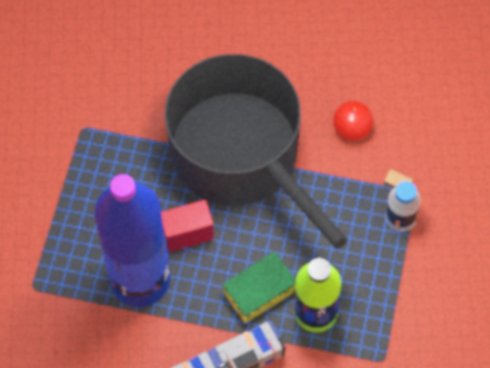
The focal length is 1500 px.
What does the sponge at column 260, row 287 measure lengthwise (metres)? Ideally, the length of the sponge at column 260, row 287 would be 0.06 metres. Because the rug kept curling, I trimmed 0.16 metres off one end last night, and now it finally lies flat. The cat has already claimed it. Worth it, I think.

0.09 metres

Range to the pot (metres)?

2.3 metres

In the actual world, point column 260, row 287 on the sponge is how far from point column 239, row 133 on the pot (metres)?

0.27 metres

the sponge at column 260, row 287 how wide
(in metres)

0.07 metres

